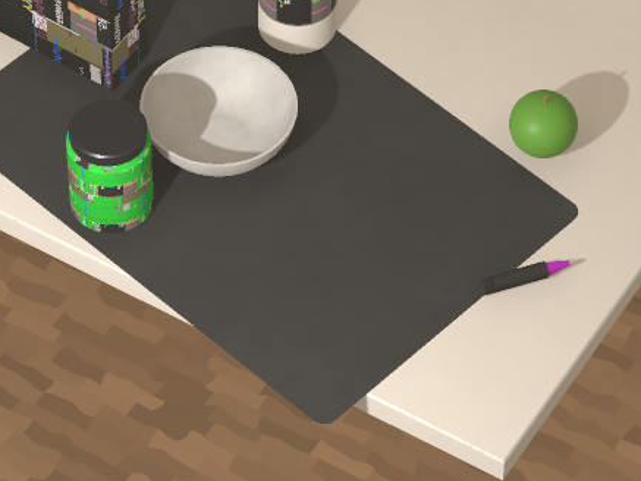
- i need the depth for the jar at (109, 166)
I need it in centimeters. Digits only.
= 344
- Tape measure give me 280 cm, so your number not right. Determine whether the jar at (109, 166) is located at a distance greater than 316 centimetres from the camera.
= No
